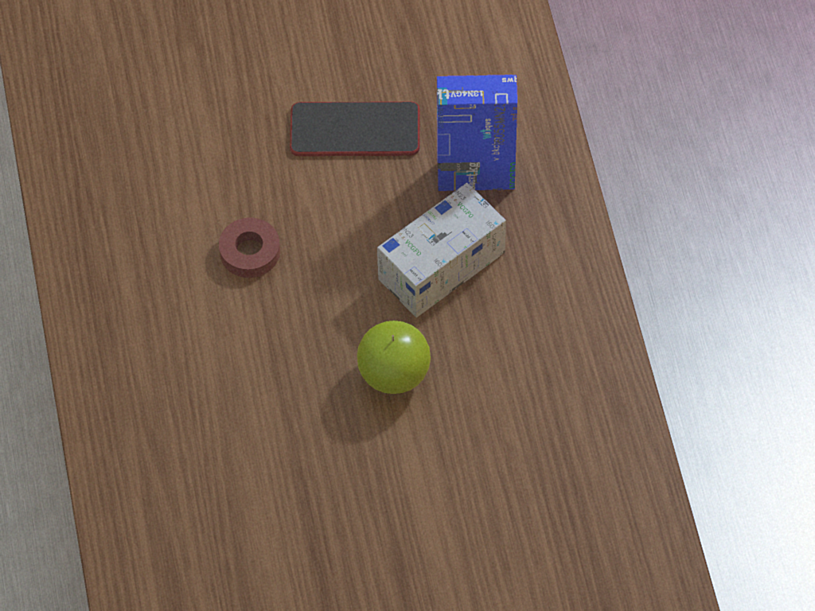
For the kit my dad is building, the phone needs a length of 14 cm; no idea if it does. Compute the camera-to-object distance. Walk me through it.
Actual span ≈ 15.1 cm
Edge pixels: (290, 128), (419, 128)
Span in pixels = 419 - 290 = 129 px
Focal length ≈ 2940 px
Distance = focal length * actual span / span in pixels = 2940 * 15.1 / 129 = 344.1 cm
